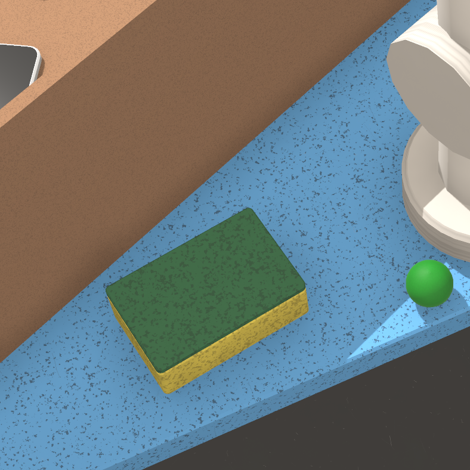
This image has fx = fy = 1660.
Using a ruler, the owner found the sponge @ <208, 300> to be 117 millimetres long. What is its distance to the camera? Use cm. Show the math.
Real span ≈ 11.7 cm (as stated)
Edge pixels: (132, 343), (284, 254)
Span in pixels = sqrt((284 - 132)^2 + (343 - 254)^2) = 176 px
Distance from the camera = focal length * real span / span in pixels = 1660 * 11.7 / 176 = 110.4 cm
